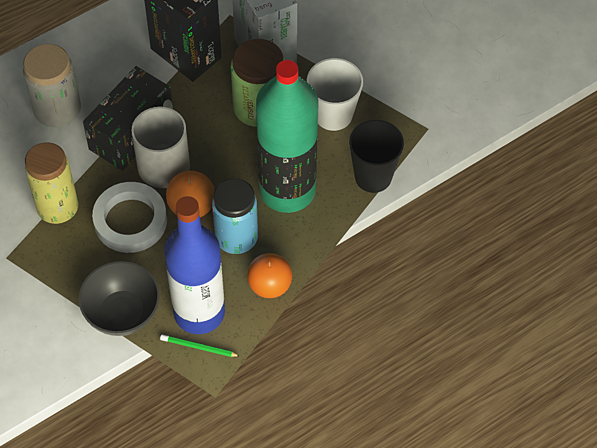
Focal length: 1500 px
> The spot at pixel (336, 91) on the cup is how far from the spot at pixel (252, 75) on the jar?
about 0.18 meters
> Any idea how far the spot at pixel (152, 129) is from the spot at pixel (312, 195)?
about 0.27 meters
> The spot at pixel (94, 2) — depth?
about 3.68 meters
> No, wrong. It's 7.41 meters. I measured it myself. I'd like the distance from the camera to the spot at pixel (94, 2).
7.41 meters
